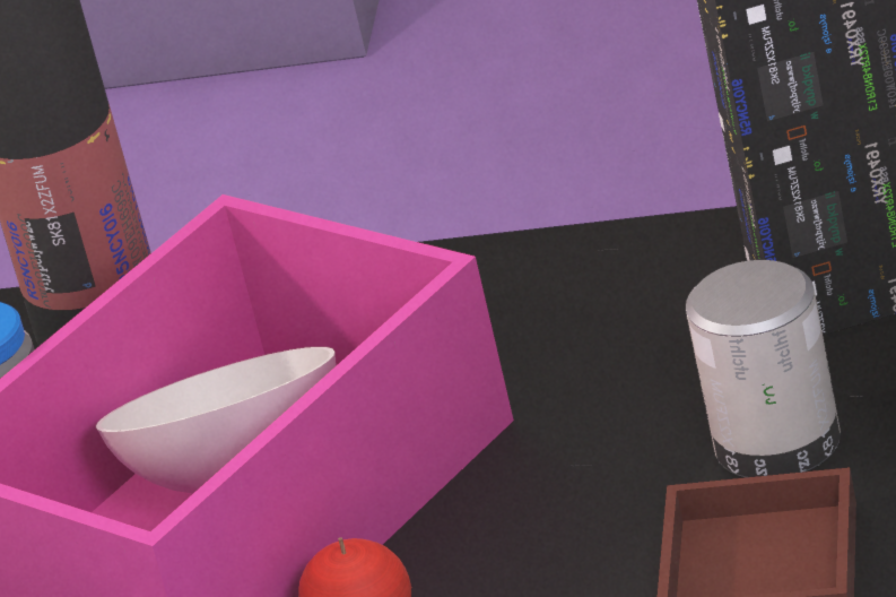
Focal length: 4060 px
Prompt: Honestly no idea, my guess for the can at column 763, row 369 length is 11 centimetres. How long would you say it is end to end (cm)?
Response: 12 centimetres.

